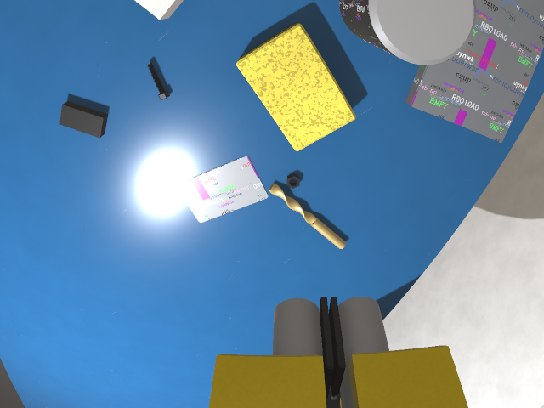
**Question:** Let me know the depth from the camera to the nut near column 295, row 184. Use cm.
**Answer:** 36.5

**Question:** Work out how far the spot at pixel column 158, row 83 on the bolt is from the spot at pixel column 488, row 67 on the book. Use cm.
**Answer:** 31.4

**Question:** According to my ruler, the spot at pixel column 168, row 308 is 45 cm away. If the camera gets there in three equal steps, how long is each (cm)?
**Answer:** 15

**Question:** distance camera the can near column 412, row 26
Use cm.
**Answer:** 17.2

